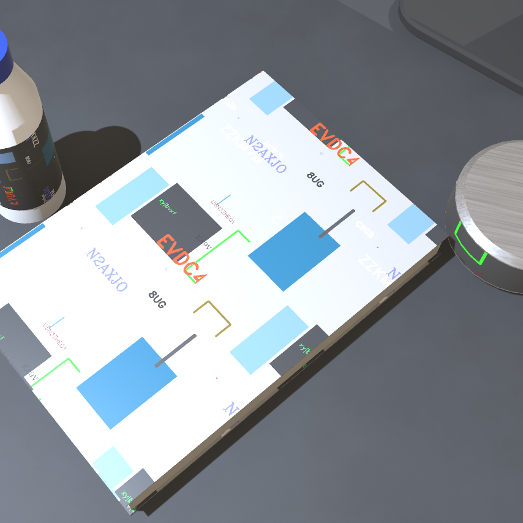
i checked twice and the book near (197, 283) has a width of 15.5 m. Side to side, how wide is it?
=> It looks closer to 15.5 cm, so I'd double-check that 15.5 m.
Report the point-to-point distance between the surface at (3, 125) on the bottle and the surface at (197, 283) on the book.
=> 12.9 cm
